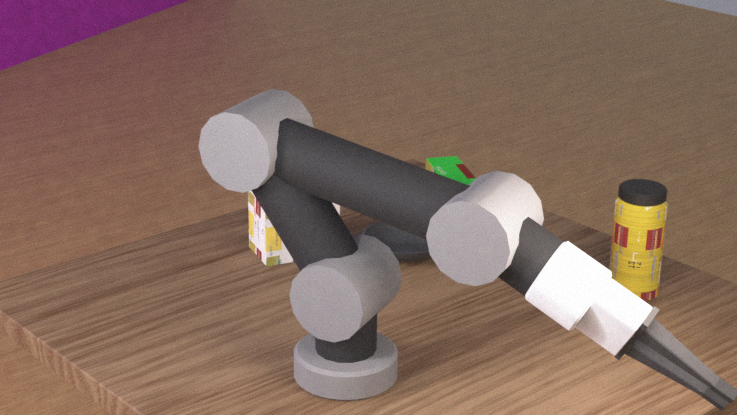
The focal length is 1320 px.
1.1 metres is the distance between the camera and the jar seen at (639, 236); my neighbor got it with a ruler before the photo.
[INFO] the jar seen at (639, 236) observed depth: 1.1 metres
